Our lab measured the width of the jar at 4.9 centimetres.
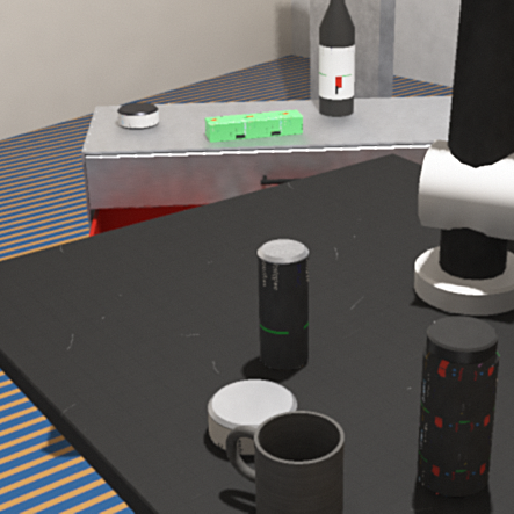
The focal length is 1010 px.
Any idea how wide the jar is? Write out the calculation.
True size: about 4.9 cm (as stated)
So the width is 4.9 cm.
